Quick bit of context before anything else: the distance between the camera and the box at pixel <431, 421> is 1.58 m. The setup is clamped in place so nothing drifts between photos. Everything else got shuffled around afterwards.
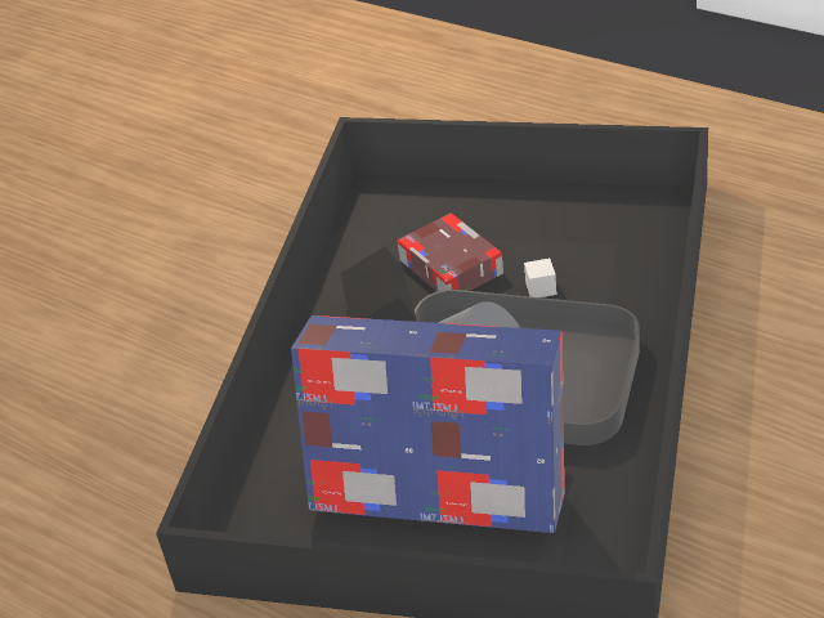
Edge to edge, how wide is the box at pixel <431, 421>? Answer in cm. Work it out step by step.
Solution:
Distance from the camera = 158.0 cm, as given
Endpoints: (299, 415), (563, 432)
Apparent size = sqrt((563 - 299)^2 + (432 - 415)^2) = 265 px
Focal length ≈ 1480 px
Actual size = distance from the camera * apparent size / focal length = 158.0 * 265 / 1480 = 28.3 cm
